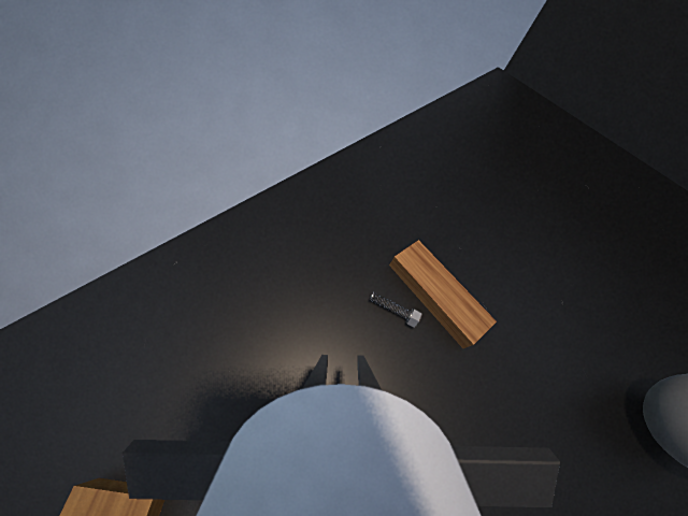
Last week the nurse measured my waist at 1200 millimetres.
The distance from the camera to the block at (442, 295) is 235 millimetres.
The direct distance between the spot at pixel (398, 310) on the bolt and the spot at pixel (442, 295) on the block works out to 38 millimetres.
